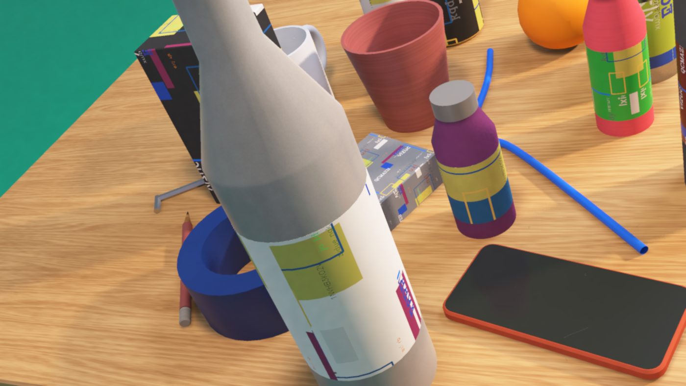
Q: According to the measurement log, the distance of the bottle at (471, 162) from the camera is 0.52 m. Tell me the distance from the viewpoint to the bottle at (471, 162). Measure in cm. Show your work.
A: Depth ≈ 52.0 cm (from the question)
There's nothing to calculate: the depth is 52.0 cm.
